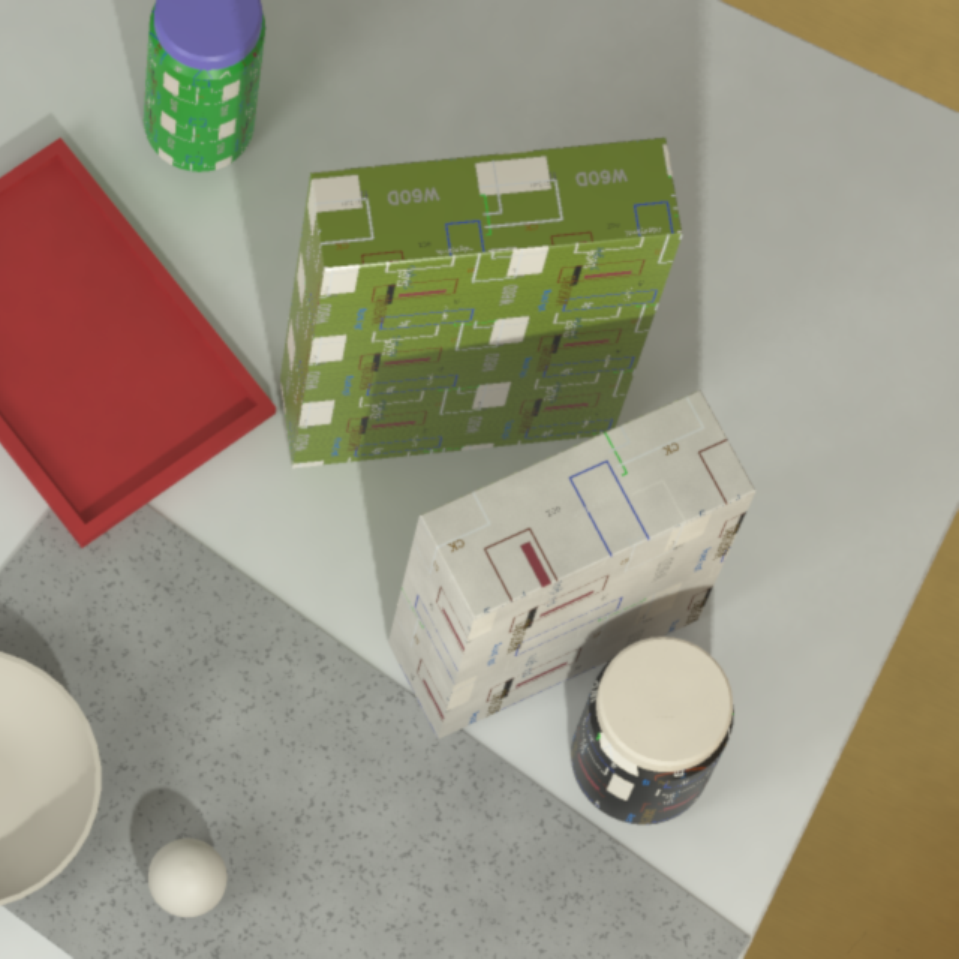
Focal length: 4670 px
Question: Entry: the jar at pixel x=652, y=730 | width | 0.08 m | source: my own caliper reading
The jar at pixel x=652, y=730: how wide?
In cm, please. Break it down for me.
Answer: Actual span = 8.0 cm (from the question)
So the width is 8.0 cm.
